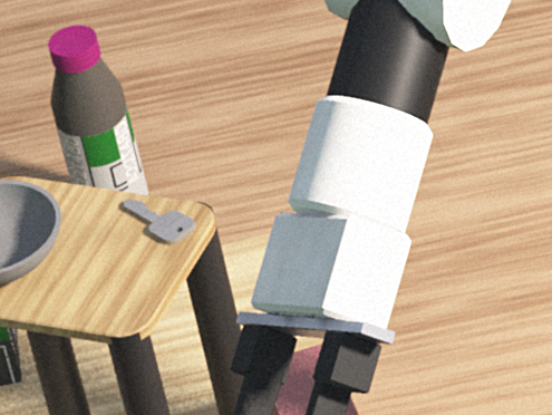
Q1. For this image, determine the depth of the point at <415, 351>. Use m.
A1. 2.88 meters.

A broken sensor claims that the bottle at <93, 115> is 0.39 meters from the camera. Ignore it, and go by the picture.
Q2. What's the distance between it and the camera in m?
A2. 2.94 meters.

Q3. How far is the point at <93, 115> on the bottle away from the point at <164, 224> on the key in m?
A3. 0.29 meters.

